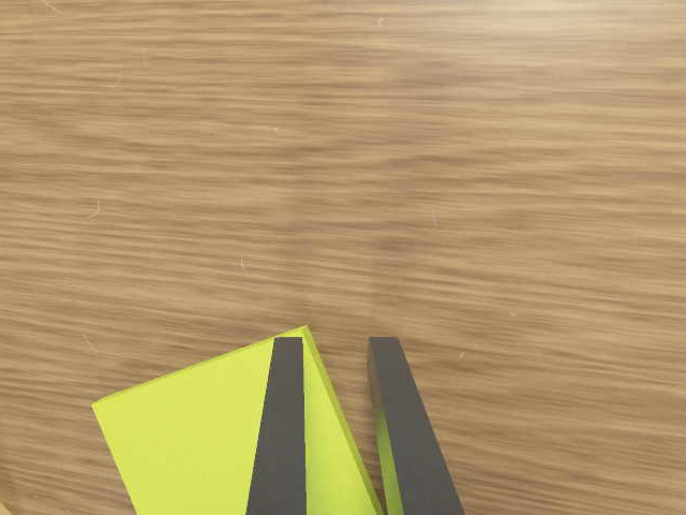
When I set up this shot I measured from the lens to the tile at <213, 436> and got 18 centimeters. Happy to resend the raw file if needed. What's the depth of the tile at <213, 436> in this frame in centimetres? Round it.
18 centimeters.
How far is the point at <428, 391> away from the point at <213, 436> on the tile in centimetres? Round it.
6 centimeters.
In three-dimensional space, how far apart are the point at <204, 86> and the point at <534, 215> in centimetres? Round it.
10 centimeters.
